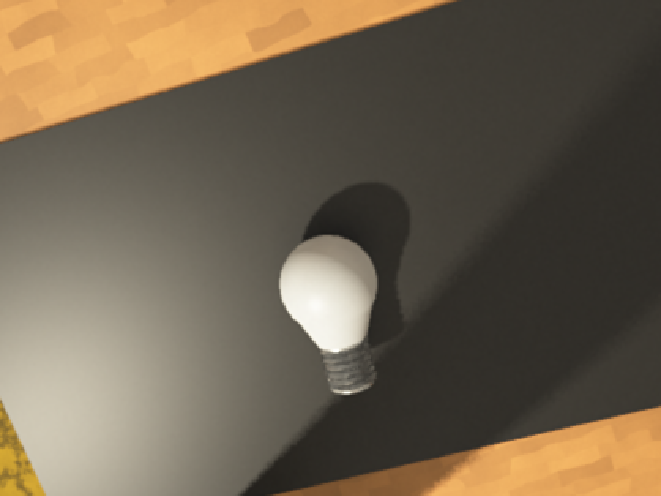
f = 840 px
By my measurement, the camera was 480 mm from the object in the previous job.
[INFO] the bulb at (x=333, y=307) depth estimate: 395 mm.
